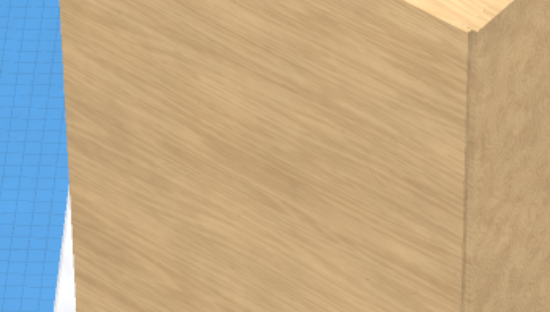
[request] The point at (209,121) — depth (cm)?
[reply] 262
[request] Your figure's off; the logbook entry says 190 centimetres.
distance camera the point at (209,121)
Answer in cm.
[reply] 190
